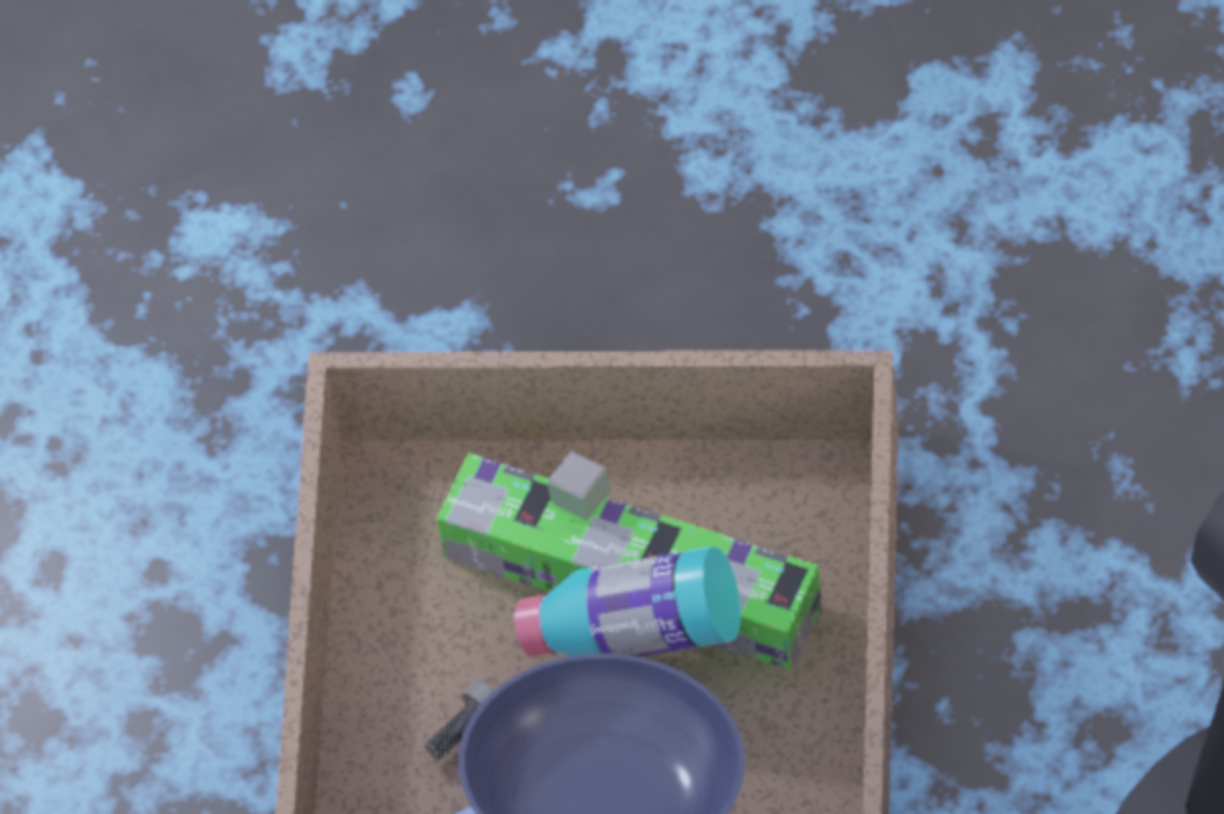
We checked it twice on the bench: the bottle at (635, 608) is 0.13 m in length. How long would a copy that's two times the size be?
0.26 m.

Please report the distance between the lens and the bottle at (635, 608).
3.91 m.

